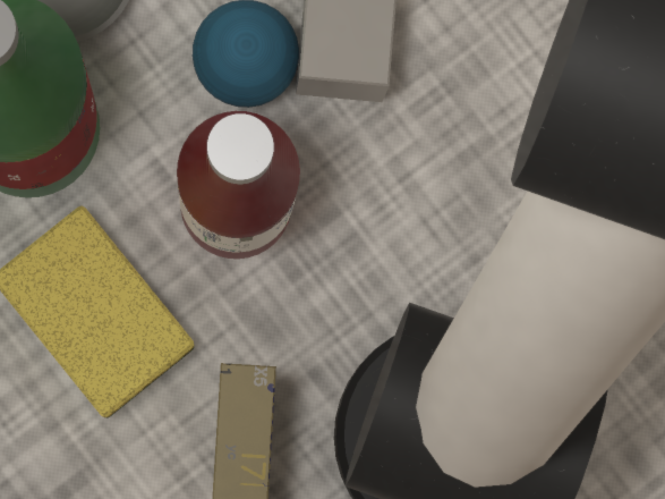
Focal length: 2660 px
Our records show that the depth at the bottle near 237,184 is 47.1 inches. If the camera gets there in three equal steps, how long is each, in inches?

15.7 inches

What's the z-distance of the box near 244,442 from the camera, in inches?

approximately 51.2 inches

